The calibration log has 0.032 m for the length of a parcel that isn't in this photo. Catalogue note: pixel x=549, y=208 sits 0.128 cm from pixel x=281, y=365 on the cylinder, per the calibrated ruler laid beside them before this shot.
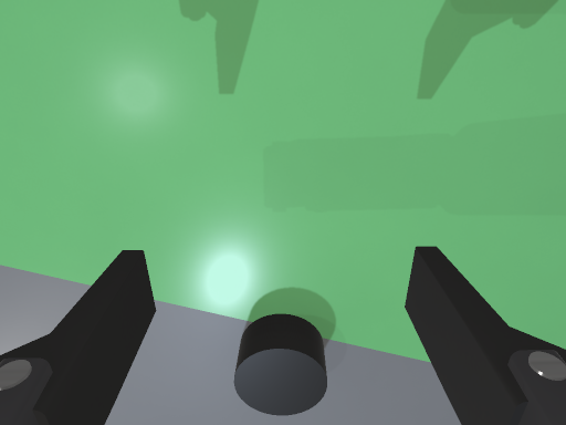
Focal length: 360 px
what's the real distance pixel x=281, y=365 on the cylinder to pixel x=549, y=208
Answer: It looks closer to 0.128 m, so I'd double-check that 0.128 cm.
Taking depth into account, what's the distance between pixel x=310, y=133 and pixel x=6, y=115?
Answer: Roughly 0.114 m
